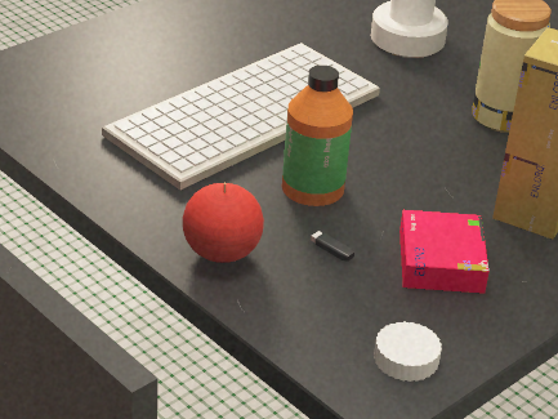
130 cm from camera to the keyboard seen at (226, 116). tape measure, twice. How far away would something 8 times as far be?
1040 cm
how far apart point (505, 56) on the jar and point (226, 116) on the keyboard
27 cm
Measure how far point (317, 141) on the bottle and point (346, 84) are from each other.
20 cm
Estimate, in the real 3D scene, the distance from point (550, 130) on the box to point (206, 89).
36 cm
